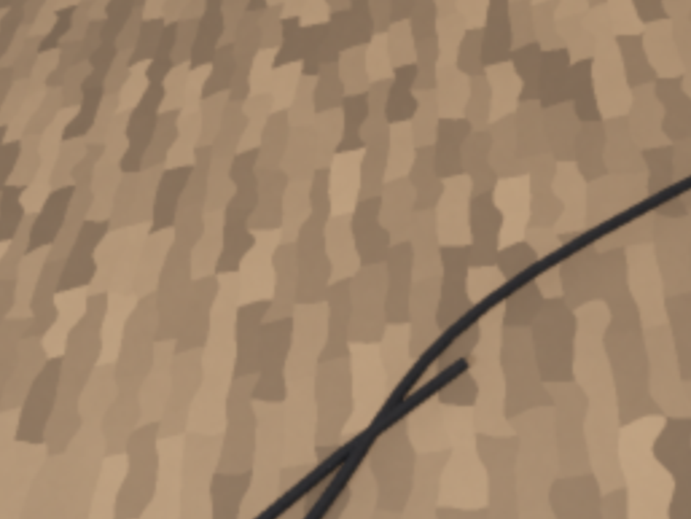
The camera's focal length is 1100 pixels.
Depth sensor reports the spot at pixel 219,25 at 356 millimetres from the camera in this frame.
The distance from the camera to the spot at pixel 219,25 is 356 millimetres.
